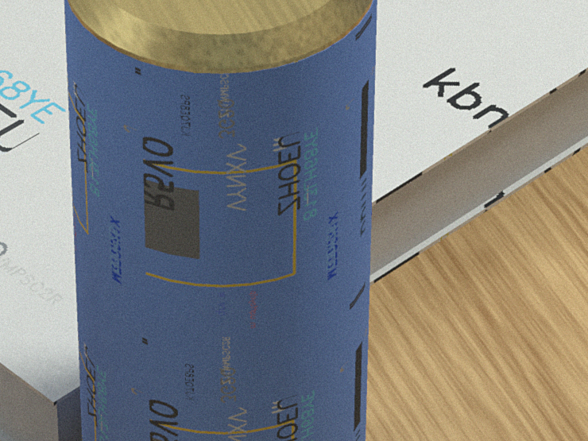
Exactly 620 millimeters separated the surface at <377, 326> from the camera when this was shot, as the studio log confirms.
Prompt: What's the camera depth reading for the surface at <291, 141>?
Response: 510 millimeters

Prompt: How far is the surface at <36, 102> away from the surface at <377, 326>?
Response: 71 millimeters

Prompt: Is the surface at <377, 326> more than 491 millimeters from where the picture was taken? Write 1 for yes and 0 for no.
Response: 1

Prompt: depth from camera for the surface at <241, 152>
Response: 508 millimeters

